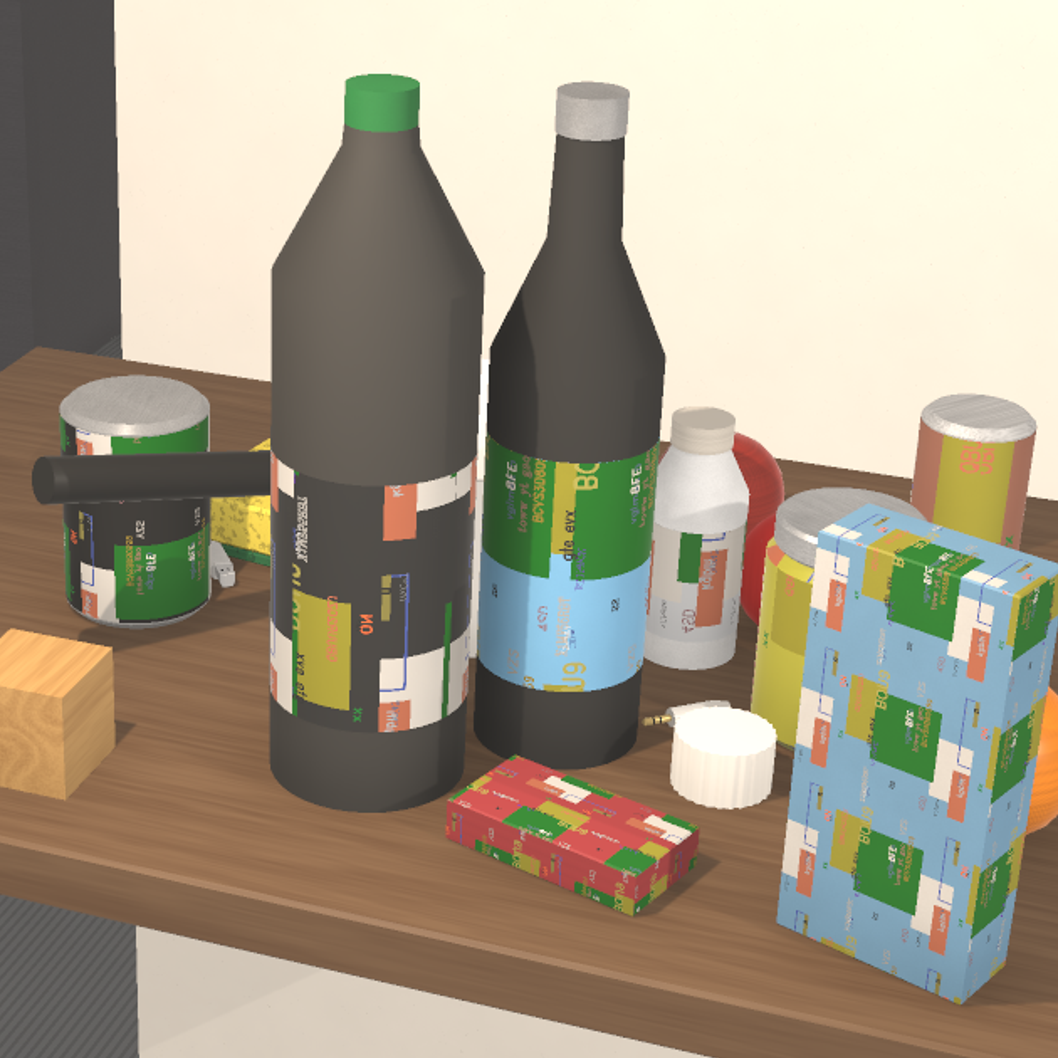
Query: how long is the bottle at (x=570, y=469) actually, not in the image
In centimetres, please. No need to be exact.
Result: 31 cm
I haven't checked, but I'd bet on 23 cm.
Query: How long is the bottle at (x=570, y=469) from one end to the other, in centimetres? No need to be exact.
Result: 31 cm
